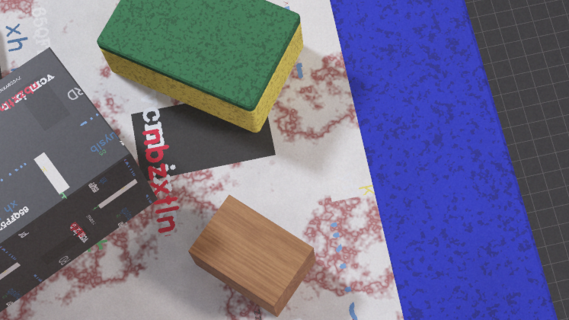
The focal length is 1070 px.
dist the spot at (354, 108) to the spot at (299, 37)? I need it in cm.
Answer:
4.9 centimeters
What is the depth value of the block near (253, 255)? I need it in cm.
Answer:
54.3 centimeters
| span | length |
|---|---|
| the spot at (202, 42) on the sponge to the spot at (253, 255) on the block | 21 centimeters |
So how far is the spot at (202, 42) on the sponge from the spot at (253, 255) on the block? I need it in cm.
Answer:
21 centimeters
